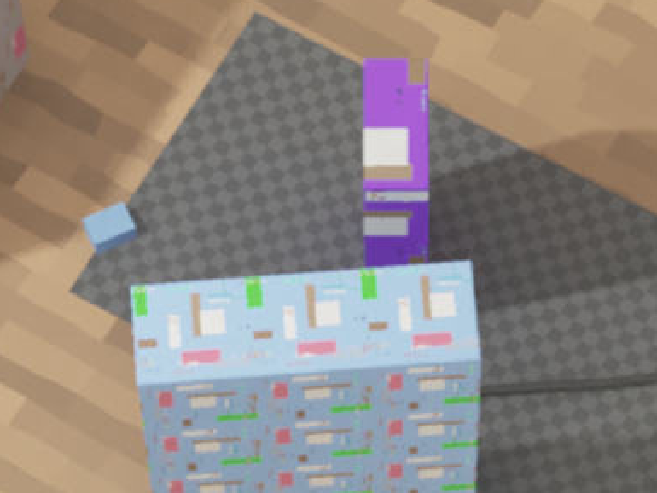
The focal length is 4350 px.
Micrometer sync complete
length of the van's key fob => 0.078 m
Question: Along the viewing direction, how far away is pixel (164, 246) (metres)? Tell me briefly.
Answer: The depth at pixel (164, 246) is 2.66 m.

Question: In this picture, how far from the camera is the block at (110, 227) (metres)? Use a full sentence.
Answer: Relative to the camera, the block at (110, 227) sits at a depth of 2.65 m.

